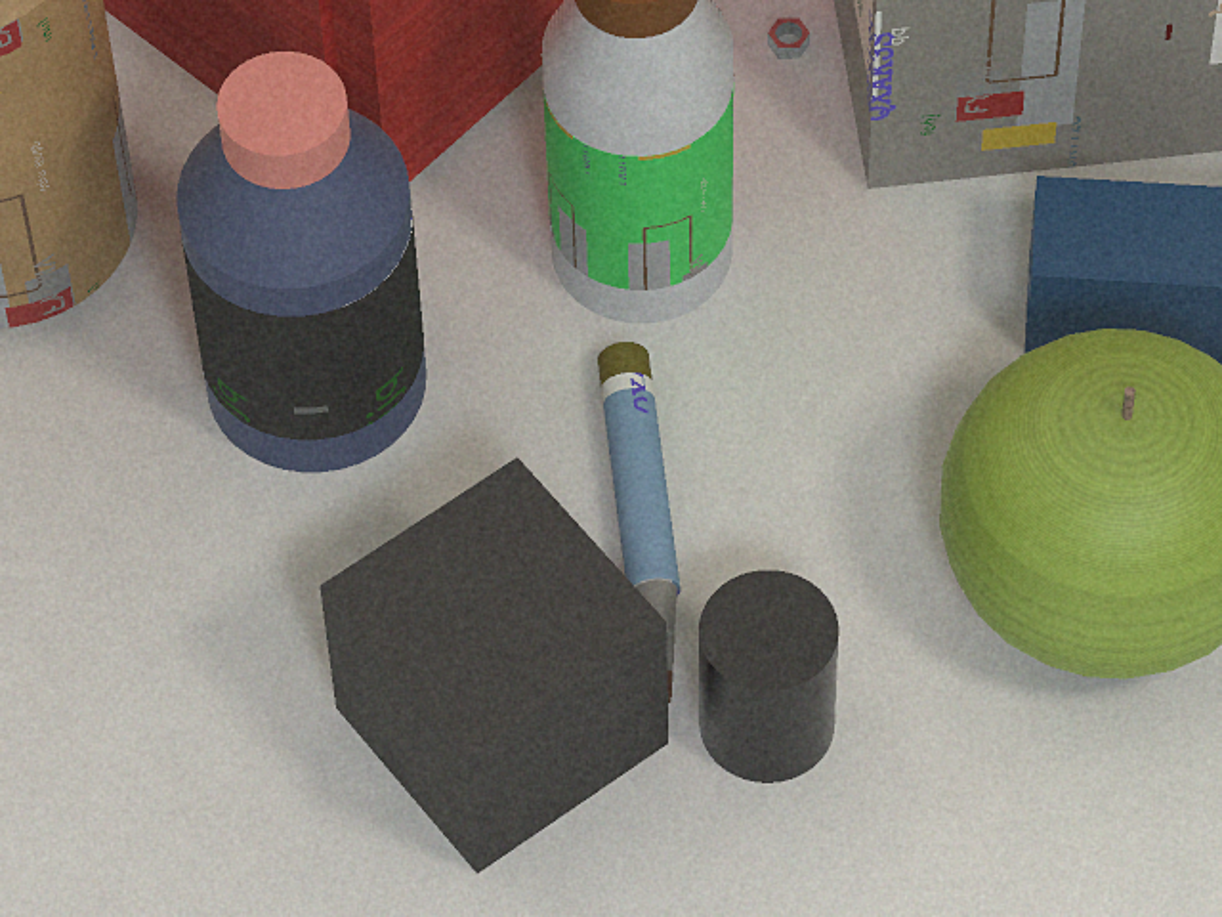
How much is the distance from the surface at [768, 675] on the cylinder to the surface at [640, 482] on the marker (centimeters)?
8.4
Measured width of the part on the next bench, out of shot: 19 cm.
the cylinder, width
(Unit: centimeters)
3.1
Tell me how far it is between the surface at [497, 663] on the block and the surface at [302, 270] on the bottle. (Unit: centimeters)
10.5
